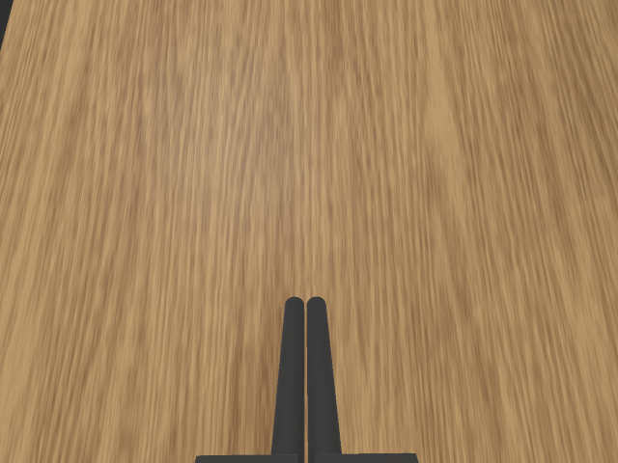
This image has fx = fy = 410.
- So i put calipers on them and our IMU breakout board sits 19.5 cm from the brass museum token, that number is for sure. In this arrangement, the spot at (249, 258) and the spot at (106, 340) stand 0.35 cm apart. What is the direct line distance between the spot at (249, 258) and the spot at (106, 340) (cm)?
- 0.35 cm can't be right. It looks like about 9.7 cm.
